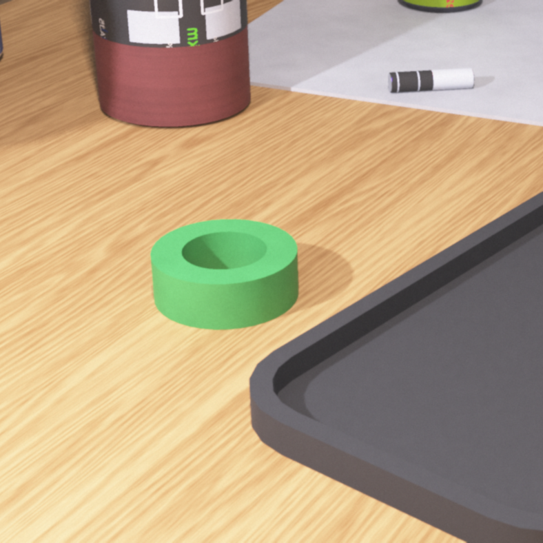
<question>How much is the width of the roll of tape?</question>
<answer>In reality, the roll of tape is 5.3 centimeters wide.</answer>
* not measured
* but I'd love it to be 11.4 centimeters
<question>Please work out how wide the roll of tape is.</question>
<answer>For the roll of tape, the width is 5.3 centimeters.</answer>
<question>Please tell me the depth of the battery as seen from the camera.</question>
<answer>Measured from the camera, the battery is 73.8 centimeters away.</answer>
